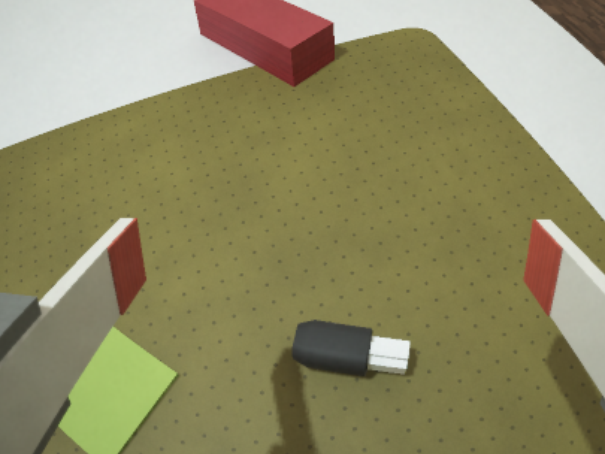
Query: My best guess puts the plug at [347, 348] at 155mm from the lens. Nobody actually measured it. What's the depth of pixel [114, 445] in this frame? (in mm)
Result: 181
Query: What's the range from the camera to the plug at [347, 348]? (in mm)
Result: 187
